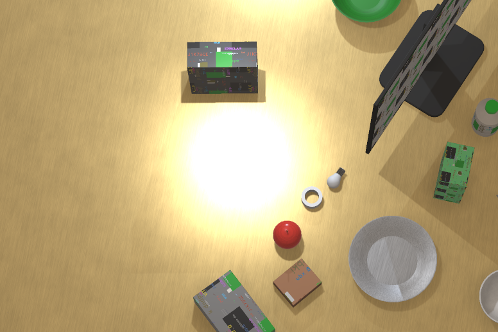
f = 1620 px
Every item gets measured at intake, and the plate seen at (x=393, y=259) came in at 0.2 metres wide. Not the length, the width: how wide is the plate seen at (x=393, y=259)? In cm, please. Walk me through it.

Real size ~ 20.0 cm (from the question)
There's nothing to calculate: the width is 20.0 cm.
